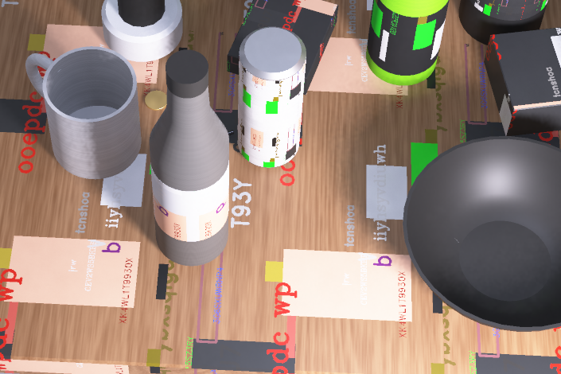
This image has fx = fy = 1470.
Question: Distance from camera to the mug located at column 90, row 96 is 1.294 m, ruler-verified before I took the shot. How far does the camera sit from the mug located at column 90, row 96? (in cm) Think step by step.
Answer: Depth = 129.4 cm, as given
There's nothing to calculate: the depth is 129.4 cm.
